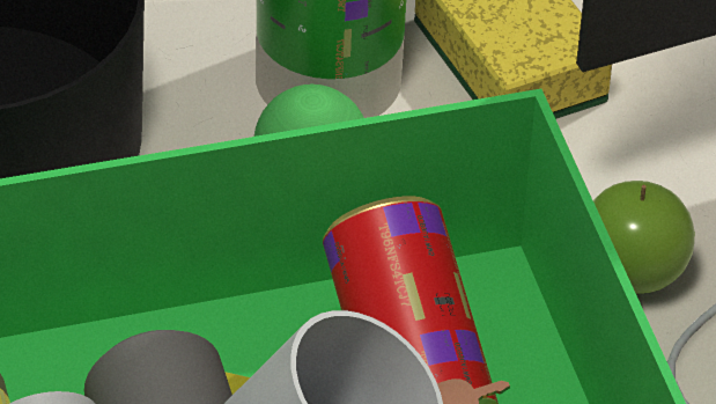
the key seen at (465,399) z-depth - 1.7 metres
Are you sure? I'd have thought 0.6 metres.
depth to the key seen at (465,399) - 1.7 metres
